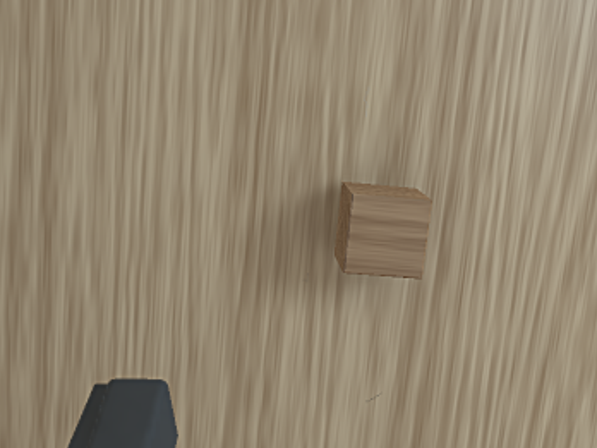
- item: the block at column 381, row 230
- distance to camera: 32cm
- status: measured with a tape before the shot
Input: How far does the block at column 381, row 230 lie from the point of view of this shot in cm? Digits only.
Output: 32
